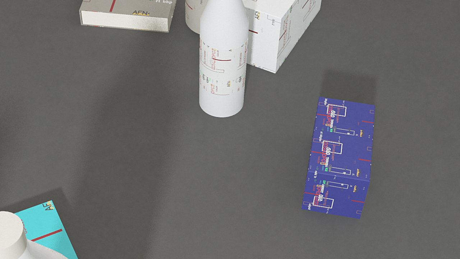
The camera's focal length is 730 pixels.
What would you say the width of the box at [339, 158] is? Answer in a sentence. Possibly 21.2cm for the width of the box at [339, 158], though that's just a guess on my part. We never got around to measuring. Edge to edge, the box at [339, 158] spans 7cm.
